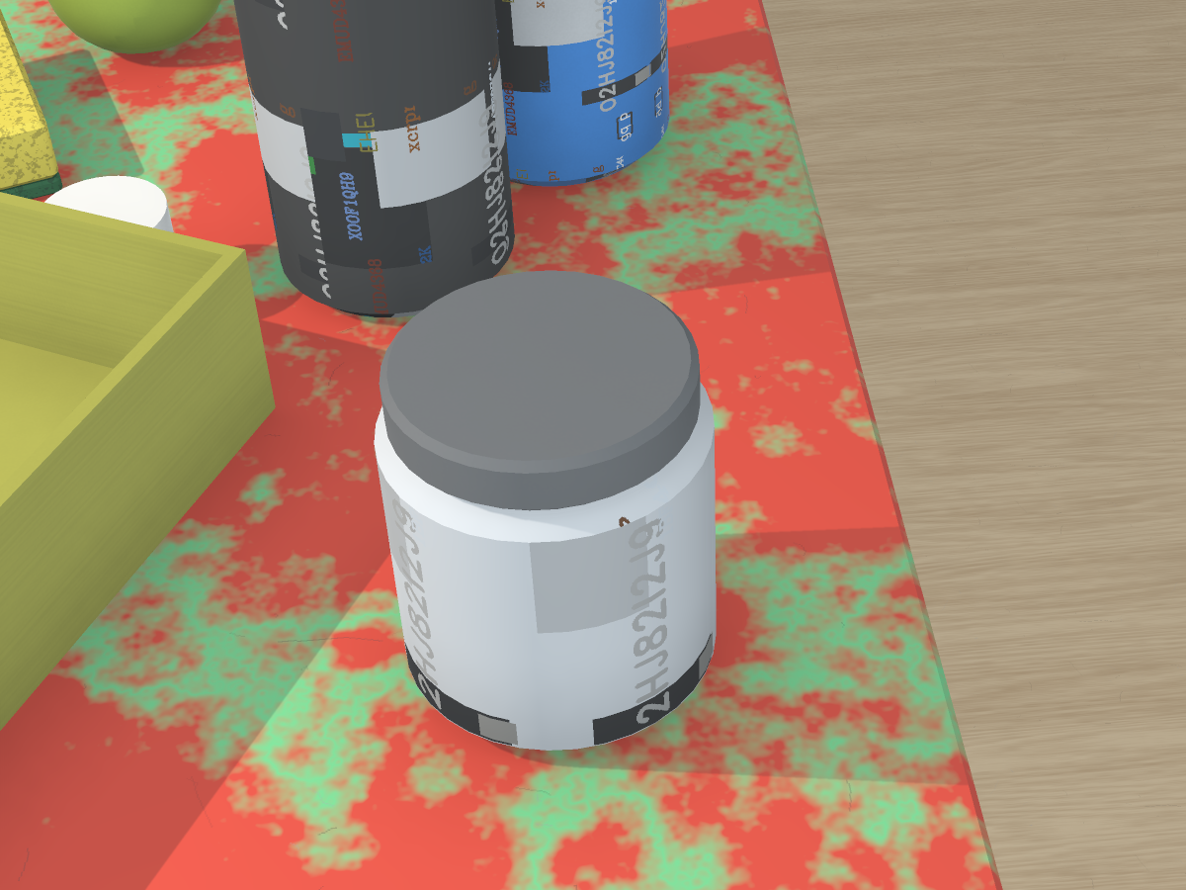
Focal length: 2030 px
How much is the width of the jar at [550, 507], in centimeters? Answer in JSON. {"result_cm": 7.9}
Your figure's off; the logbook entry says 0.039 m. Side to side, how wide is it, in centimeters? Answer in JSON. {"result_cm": 3.9}
